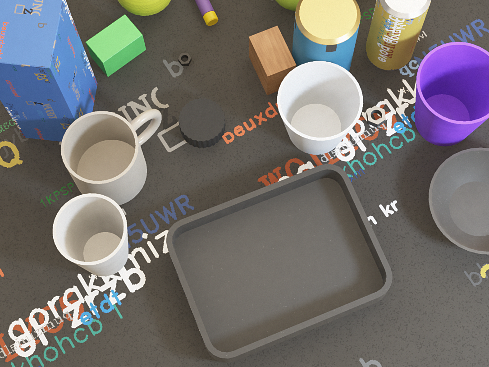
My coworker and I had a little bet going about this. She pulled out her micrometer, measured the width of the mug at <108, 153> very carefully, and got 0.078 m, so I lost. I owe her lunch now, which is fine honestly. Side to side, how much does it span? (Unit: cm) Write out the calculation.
Actual size = 7.8 cm (from the question)
Answer: 7.8 cm
